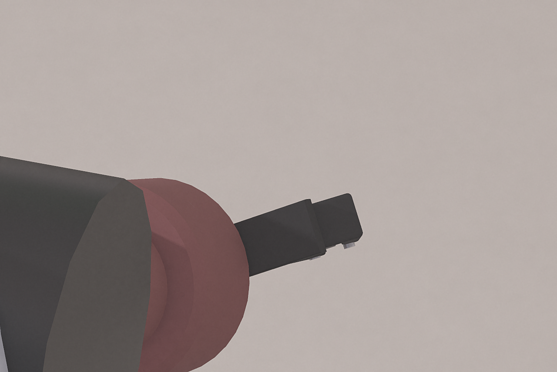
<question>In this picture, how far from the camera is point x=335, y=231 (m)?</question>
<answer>0.682 meters</answer>
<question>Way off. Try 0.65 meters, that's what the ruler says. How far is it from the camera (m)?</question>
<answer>0.65 meters</answer>
